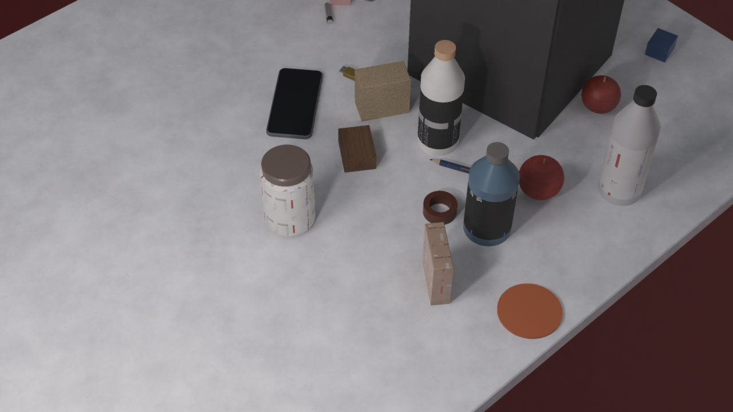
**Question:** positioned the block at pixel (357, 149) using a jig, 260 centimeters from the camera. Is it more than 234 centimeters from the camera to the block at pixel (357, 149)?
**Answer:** yes

